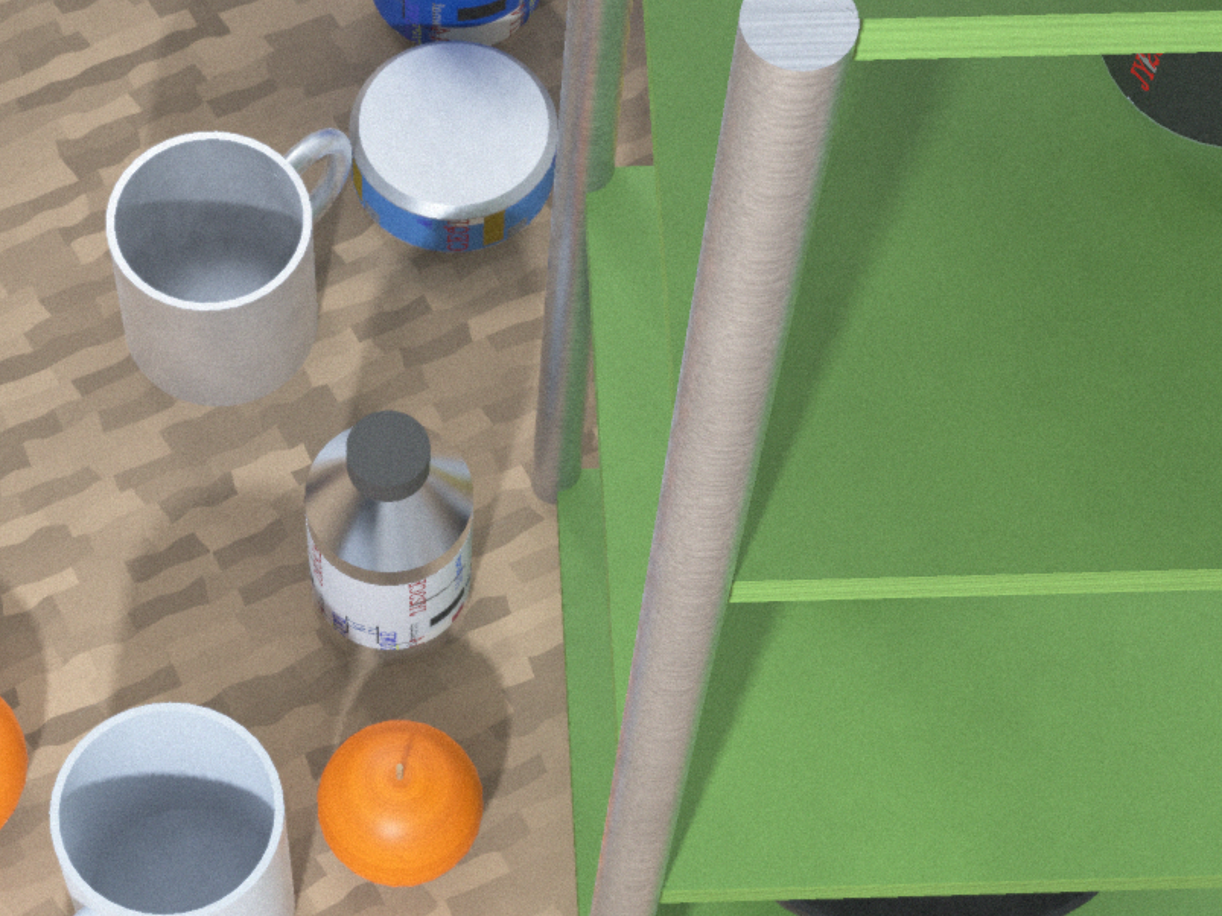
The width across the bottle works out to 0.059 m.
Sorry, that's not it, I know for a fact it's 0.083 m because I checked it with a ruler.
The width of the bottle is 0.083 m.
